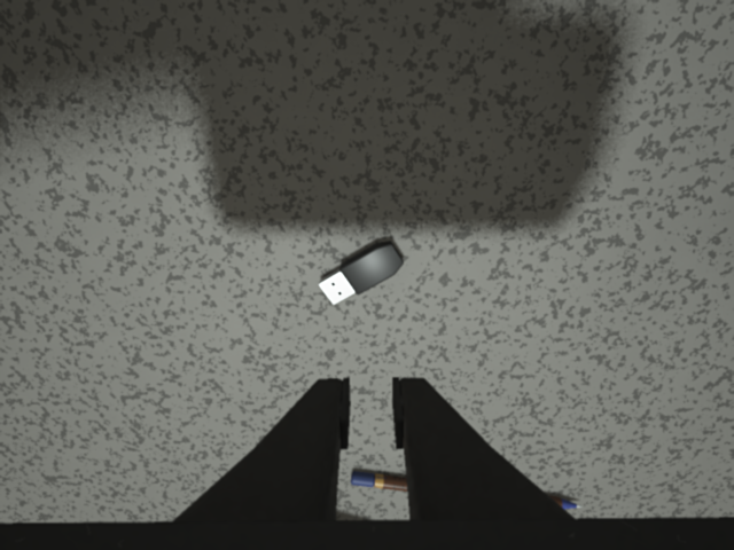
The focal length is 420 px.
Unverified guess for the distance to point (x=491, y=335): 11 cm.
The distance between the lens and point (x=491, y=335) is 19.9 cm.
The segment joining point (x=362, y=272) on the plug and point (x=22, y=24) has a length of 15.5 cm.
